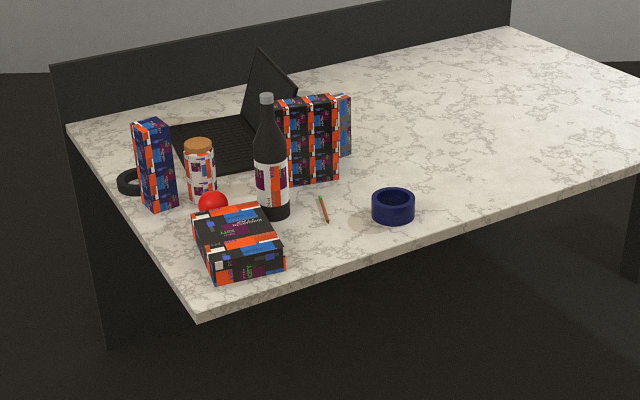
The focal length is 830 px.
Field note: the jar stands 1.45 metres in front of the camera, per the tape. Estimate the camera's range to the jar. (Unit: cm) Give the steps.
Depth ≈ 145.0 cm (from the question)
Answer: 145.0 cm
